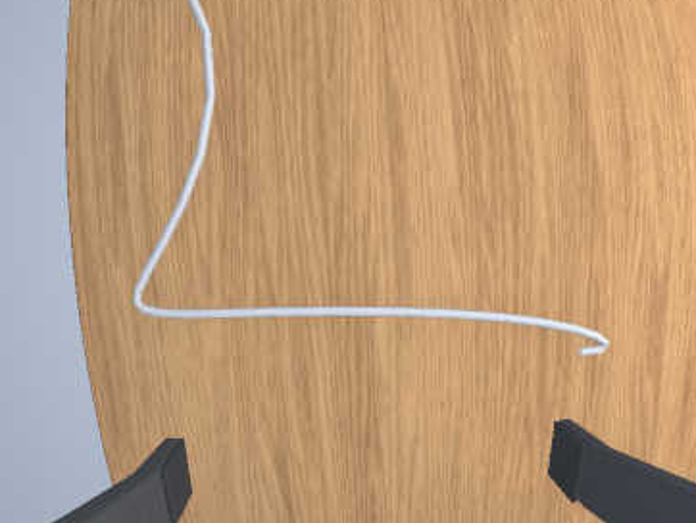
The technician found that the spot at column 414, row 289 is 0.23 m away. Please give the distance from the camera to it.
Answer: 0.23 m
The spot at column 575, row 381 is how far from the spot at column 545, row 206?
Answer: Roughly 0.09 m
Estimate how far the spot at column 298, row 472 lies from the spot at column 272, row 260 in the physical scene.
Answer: Roughly 0.11 m
